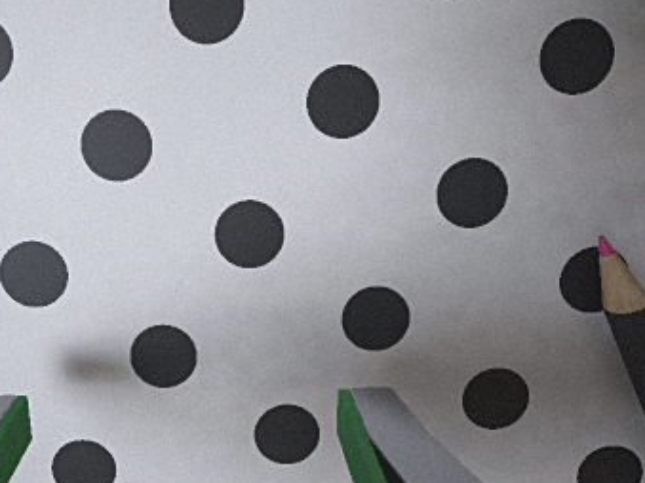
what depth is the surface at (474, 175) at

13.3 cm or so.

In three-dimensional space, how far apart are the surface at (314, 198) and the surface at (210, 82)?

My estimate is 3.5 cm.

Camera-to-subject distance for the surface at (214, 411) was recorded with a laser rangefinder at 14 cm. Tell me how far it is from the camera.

14 cm from the camera.

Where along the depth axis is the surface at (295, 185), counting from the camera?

Depth: 13 cm.

